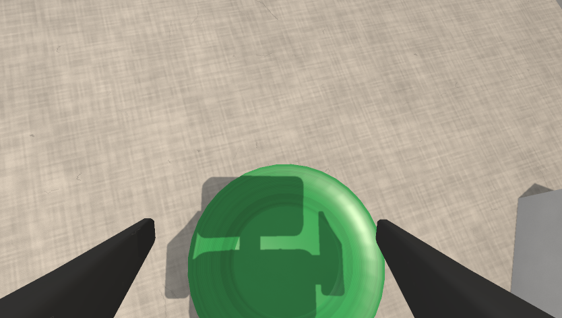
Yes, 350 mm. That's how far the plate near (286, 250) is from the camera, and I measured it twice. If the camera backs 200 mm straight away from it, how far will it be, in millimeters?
550
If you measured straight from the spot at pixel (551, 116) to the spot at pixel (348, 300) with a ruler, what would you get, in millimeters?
402
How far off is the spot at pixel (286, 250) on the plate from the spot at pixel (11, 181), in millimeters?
297
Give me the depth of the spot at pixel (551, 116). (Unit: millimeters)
464
